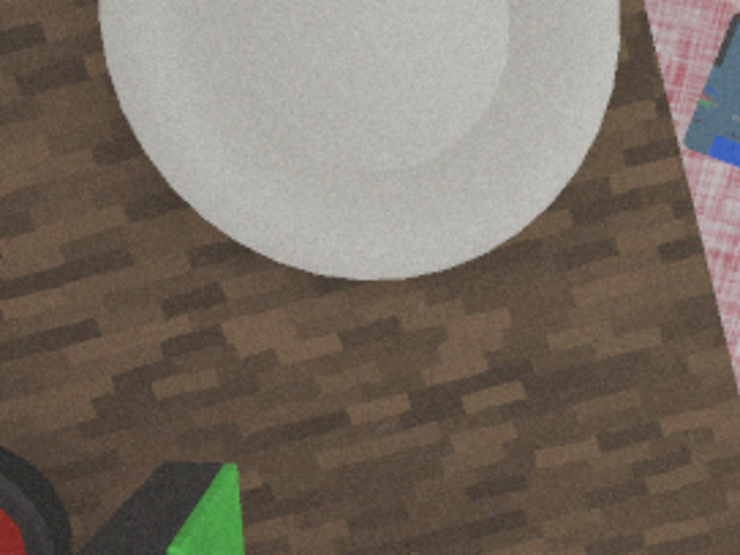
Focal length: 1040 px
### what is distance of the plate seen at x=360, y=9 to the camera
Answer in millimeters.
Approx. 396 millimeters

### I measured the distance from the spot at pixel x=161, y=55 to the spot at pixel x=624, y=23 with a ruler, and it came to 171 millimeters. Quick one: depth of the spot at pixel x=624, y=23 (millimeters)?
Approx. 383 millimeters

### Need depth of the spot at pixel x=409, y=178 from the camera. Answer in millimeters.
Approx. 406 millimeters

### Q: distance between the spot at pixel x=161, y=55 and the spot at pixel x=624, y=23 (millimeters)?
171 millimeters

